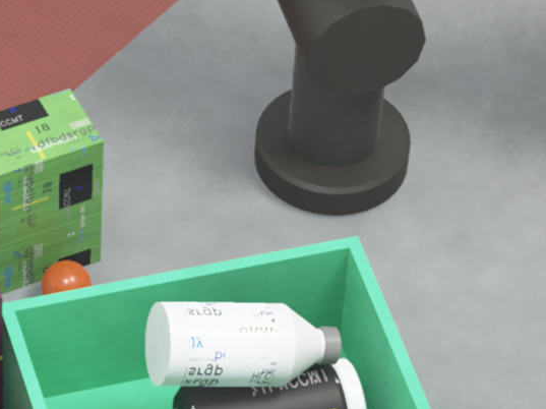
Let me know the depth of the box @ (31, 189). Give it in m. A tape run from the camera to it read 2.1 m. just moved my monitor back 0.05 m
2.1 m
